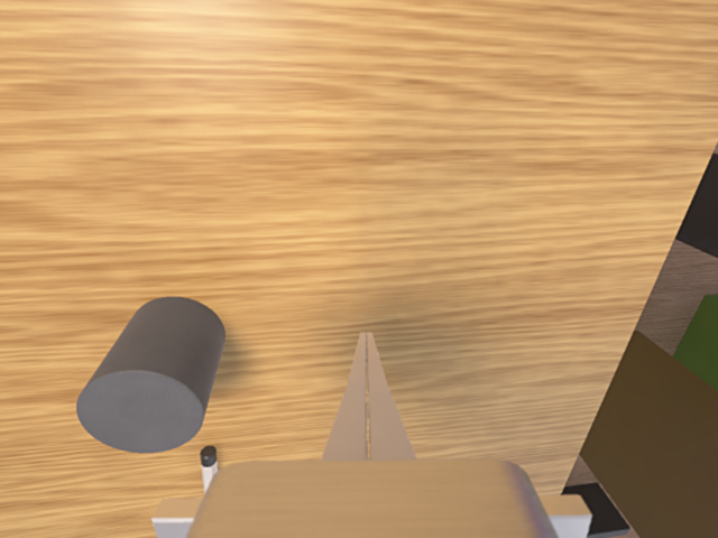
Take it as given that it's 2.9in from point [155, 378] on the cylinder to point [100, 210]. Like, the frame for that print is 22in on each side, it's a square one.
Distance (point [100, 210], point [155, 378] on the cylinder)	2.9in
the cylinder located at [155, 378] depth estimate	5.3in
